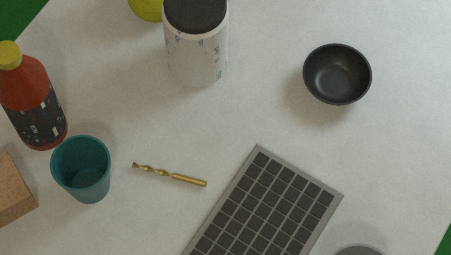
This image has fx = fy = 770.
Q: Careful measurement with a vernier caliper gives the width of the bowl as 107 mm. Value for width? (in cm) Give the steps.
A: Physical span = 10.7 cm, as given
So the width is 10.7 cm.
